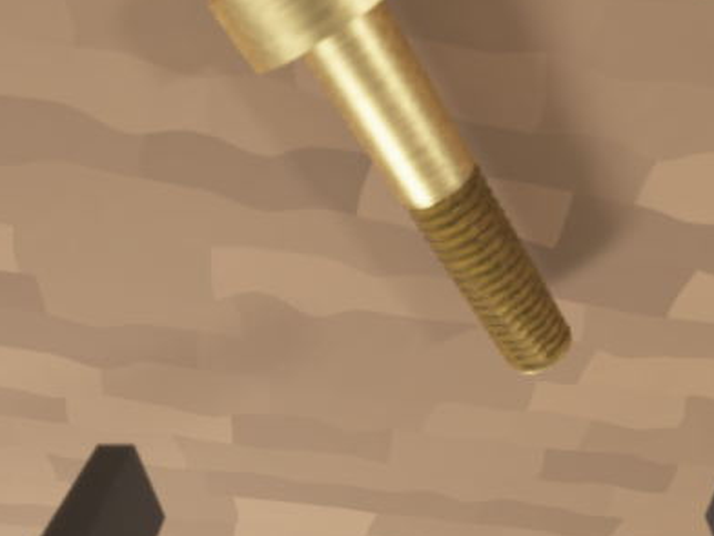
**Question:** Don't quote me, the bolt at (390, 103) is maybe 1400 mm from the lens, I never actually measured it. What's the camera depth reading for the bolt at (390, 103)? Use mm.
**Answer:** 125

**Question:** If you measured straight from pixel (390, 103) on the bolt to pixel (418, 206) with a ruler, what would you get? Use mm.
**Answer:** 24

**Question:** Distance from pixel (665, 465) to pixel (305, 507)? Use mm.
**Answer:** 141

